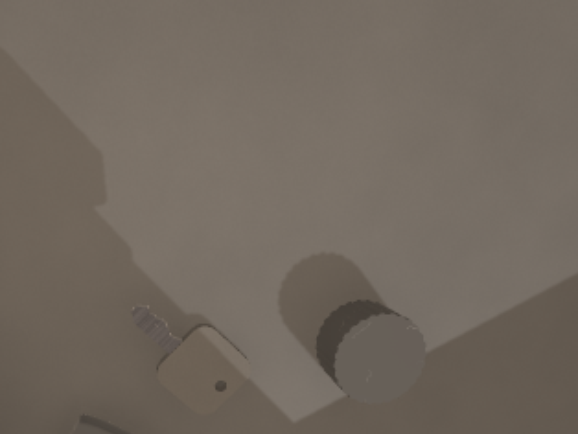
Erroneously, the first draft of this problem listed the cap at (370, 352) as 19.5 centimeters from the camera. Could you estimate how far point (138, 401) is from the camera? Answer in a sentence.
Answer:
Measured from the camera, point (138, 401) is 13.9 centimeters away.
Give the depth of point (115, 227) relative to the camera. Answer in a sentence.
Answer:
The camera is separated from point (115, 227) by 13.4 centimeters.
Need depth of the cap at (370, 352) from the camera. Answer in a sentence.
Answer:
The z-distance from the camera to the cap at (370, 352) is 14.3 centimeters.
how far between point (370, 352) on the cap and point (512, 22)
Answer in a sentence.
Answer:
Going straight from point (370, 352) on the cap to point (512, 22) covers 10.5 centimeters.
